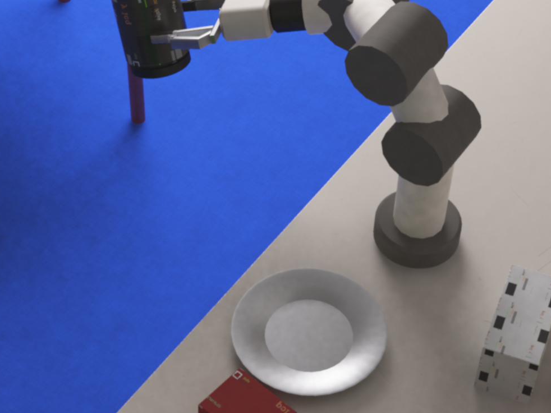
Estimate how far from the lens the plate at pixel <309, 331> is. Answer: 1.72 m
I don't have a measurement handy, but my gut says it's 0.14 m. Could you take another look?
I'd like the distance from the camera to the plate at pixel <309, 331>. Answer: 1.72 m
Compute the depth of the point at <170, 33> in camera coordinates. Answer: 1.79 m
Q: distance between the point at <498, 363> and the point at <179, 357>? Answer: 0.37 m
